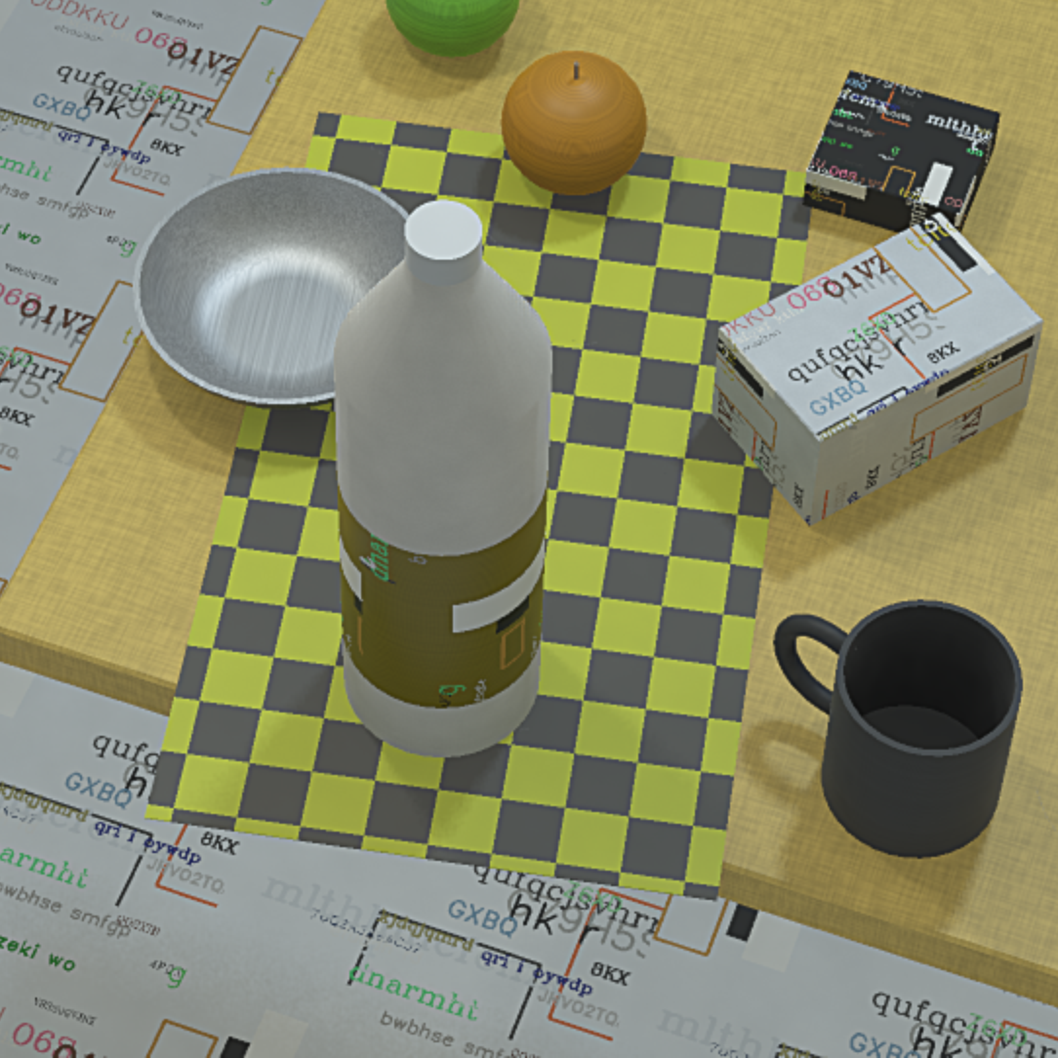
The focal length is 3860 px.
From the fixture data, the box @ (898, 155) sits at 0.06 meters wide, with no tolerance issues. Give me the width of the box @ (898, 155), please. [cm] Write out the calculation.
Real span ≈ 6.0 cm (as stated)
No estimate is needed, so the answer is 6.0 cm.
